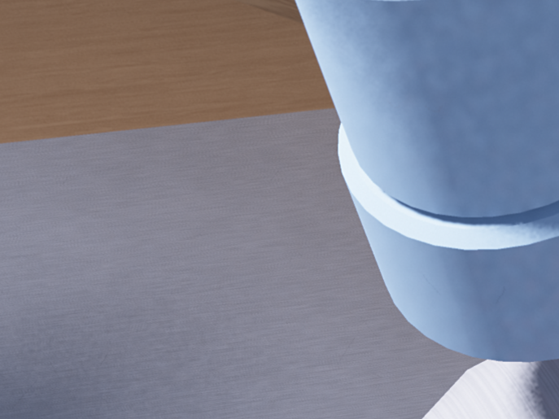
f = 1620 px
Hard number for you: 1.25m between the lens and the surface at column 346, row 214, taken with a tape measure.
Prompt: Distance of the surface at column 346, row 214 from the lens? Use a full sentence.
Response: The distance between the lens and the surface at column 346, row 214 is 1.25m.

